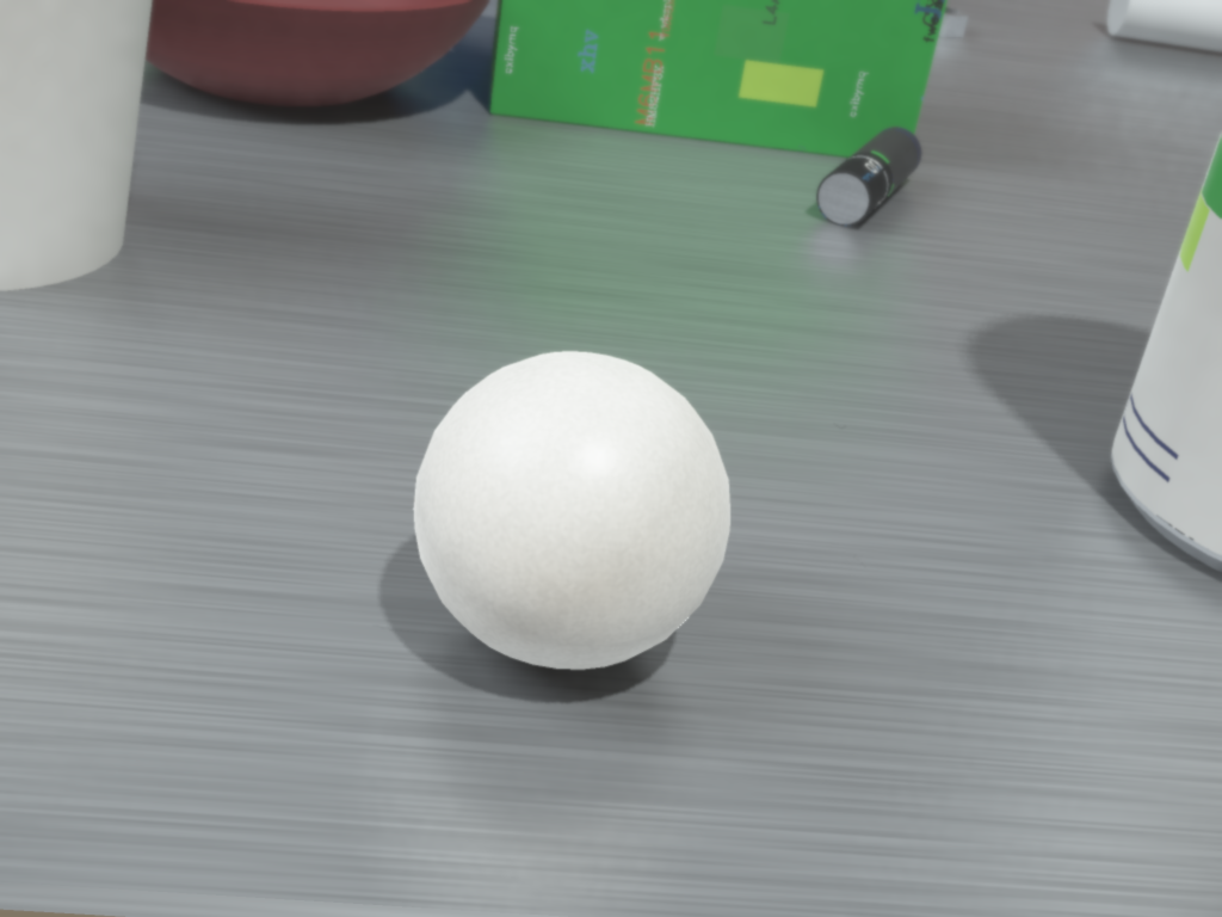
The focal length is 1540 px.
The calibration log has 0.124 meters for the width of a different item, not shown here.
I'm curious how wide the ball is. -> 0.041 meters
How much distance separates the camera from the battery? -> 0.383 meters
